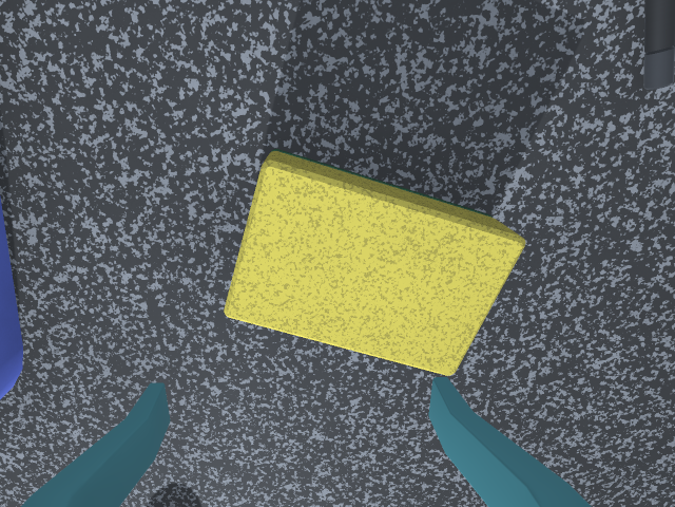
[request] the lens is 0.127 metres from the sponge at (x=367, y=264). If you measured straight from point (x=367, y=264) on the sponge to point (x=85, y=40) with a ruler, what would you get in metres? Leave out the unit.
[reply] 0.116
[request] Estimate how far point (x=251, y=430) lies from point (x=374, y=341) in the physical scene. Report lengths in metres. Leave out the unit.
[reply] 0.089
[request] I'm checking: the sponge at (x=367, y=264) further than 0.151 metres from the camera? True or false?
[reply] false
